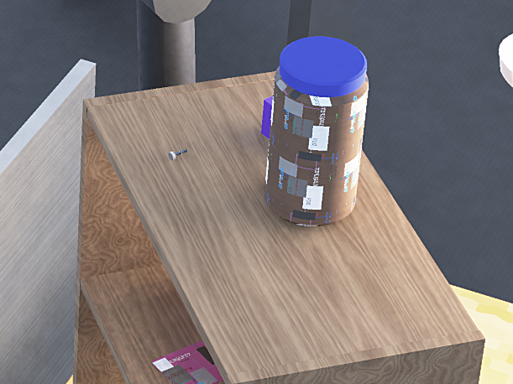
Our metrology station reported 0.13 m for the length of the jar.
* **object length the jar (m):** 0.13
